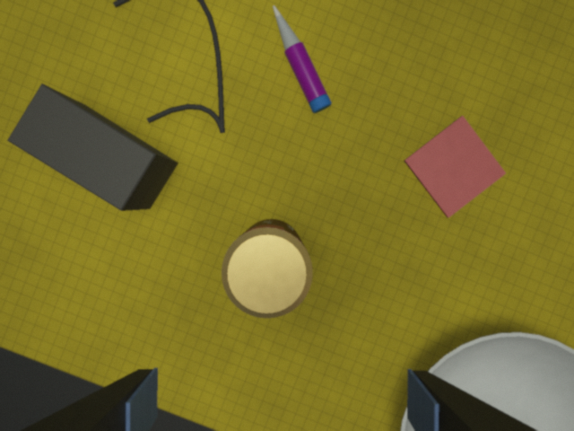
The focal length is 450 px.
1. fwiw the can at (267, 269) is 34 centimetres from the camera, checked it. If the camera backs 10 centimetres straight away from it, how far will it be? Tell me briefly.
Going by the figure you gave, it's 44 centimetres.
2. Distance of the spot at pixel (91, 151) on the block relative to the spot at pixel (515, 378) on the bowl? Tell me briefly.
I get 51.7 centimetres.
